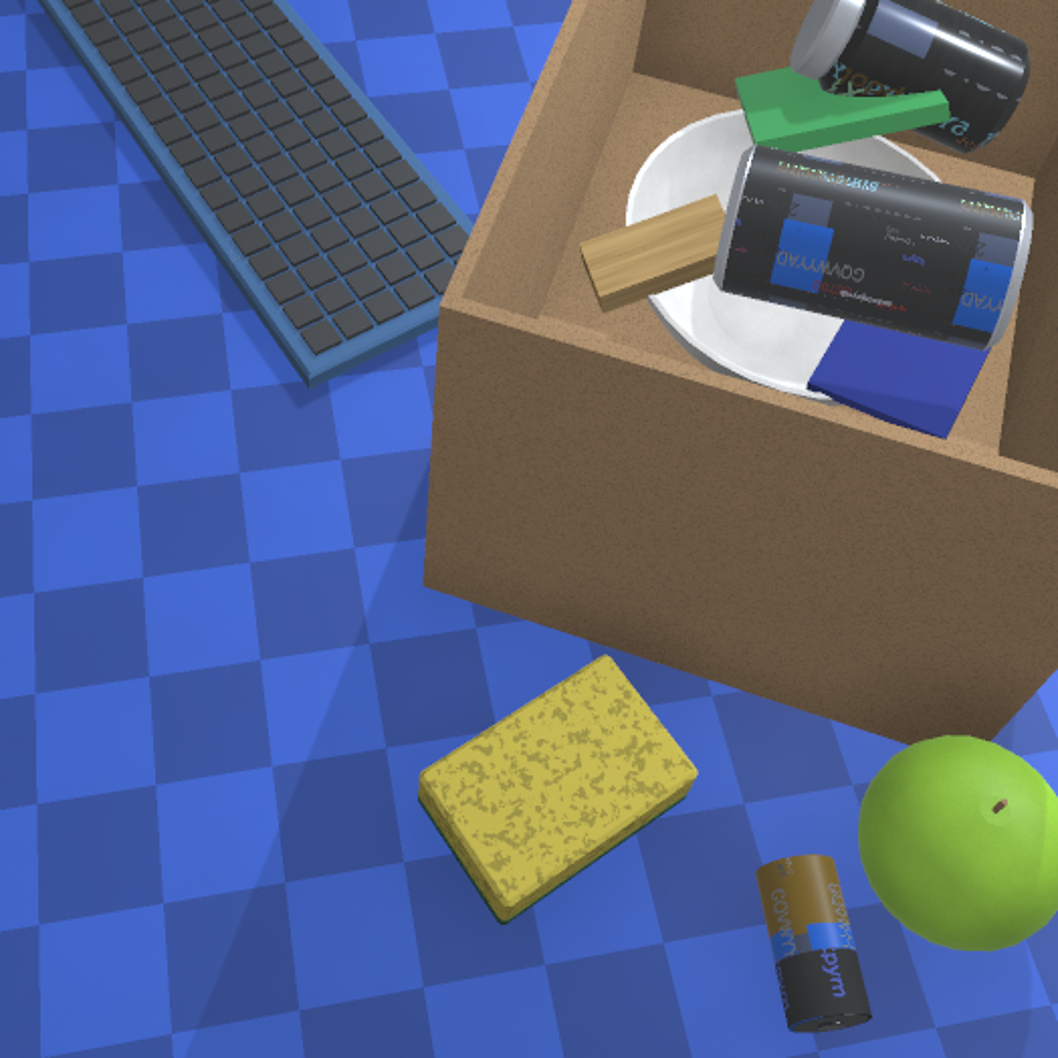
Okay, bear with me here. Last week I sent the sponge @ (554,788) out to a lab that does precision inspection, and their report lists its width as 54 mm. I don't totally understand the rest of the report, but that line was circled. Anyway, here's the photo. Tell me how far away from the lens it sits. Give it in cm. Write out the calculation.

Physical span = 5.4 cm, as given
Opposite edges: (509, 714), (603, 855)
Span in pixels = √((603 - 509)² + (855 - 714)²) = 169 px
Focal length ≈ 1470 px
Depth = focal length × physical span / span in pixels = 1470 × 5.4 / 169 = 47.0 cm
